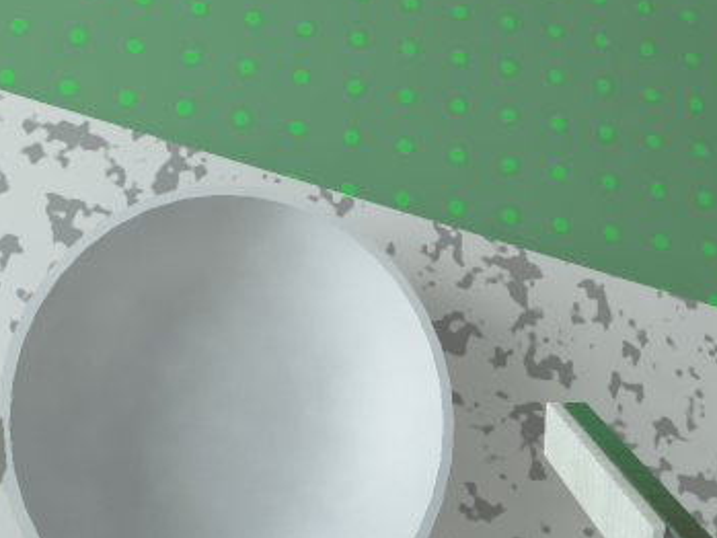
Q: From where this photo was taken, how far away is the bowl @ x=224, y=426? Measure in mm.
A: 226
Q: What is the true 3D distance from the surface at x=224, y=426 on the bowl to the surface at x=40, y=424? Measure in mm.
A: 51
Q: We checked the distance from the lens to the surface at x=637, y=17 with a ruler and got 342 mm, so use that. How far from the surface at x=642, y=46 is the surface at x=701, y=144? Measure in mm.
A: 46
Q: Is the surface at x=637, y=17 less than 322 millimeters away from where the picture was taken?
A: Nope
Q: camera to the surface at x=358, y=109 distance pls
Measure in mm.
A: 292
